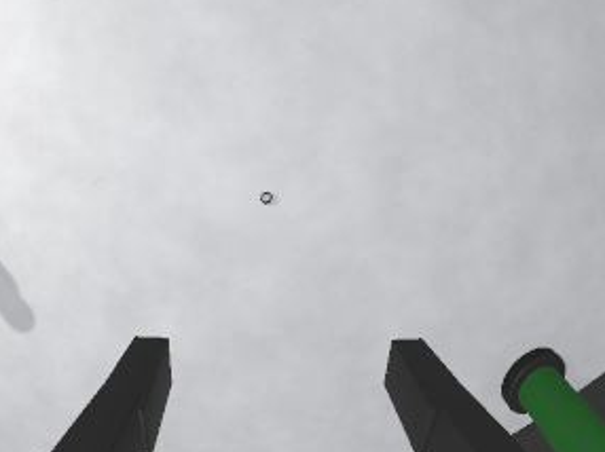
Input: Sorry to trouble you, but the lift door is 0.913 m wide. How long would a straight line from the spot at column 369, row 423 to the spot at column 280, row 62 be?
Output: 0.396 m
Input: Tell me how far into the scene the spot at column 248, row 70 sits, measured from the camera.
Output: 0.349 m
